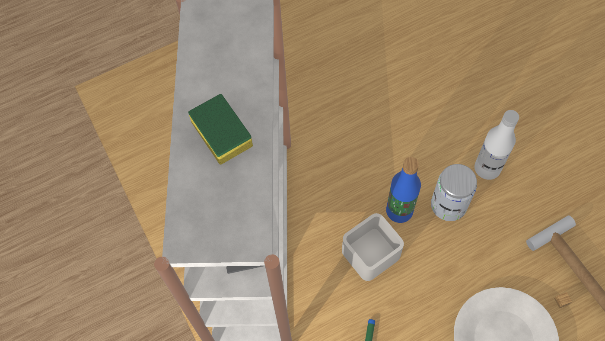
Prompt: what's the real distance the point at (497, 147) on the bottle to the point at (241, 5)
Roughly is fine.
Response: 2 feet

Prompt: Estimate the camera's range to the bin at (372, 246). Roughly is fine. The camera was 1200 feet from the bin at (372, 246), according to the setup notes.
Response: That 1200 feet doesn't fit this picture. I'd estimate 5 feet.

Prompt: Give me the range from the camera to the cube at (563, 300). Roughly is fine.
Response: 5 feet

